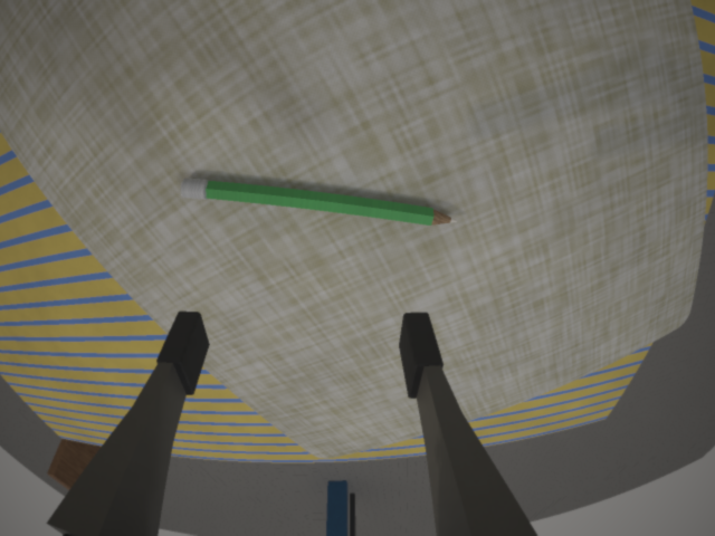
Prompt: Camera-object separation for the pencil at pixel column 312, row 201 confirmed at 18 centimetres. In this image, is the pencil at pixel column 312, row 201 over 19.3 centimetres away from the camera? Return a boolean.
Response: False

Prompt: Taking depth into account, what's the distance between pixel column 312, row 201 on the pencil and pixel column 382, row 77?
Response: 6.8 centimetres

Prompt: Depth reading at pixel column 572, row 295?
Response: 23.3 centimetres.

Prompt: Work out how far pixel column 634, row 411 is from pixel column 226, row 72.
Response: I get 280.3 centimetres.

